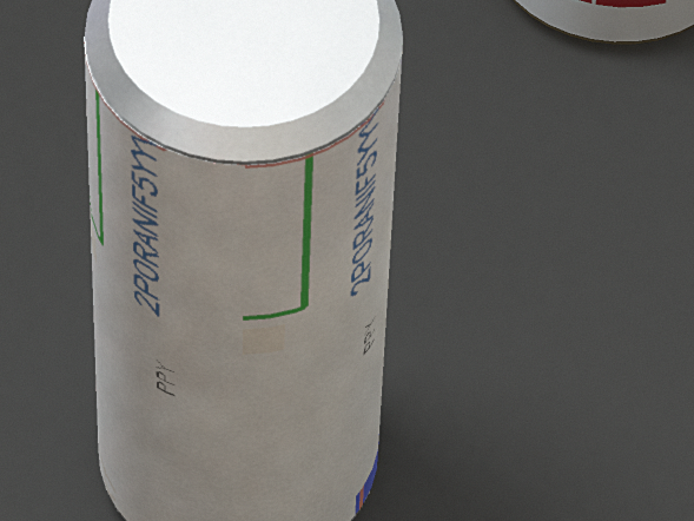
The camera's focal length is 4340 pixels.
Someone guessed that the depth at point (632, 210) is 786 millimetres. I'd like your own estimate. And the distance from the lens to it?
Its depth is about 867 millimetres.
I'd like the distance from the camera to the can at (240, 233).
About 724 millimetres from the camera.
